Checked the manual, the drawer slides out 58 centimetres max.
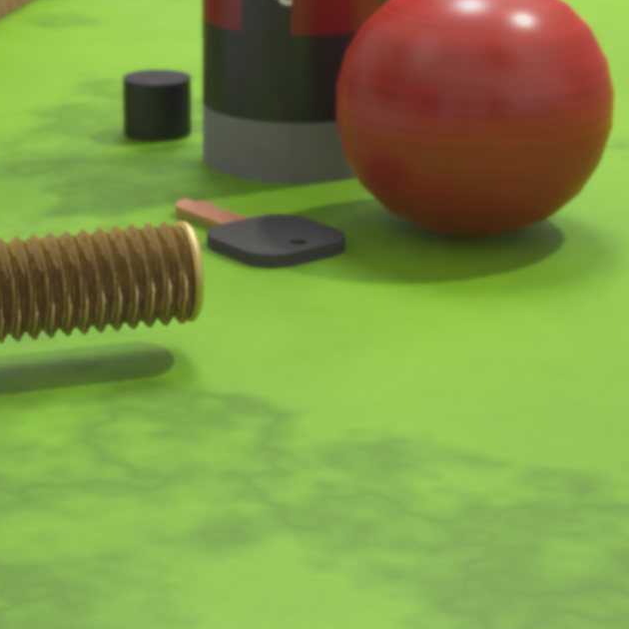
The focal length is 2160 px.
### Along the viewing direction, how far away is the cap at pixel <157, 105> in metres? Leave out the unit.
0.561

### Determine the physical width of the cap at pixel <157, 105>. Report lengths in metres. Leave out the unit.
0.018

